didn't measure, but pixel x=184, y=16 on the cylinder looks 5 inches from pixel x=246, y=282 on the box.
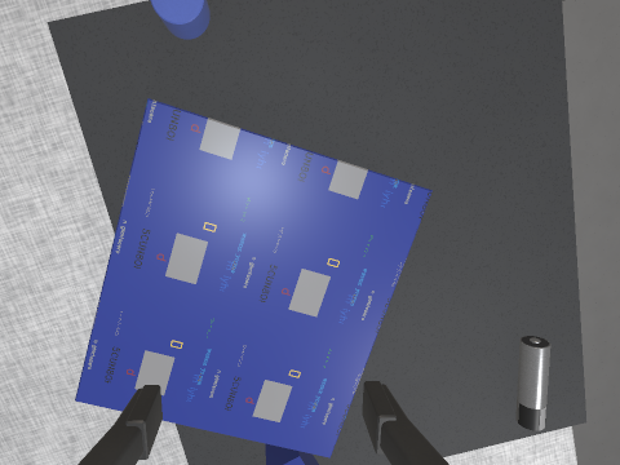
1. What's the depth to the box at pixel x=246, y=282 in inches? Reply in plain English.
The range from the camera to the box at pixel x=246, y=282 is 8 inches.
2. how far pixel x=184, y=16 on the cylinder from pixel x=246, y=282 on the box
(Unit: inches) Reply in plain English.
The Euclidean distance from pixel x=184, y=16 on the cylinder to pixel x=246, y=282 on the box measures 6 inches.
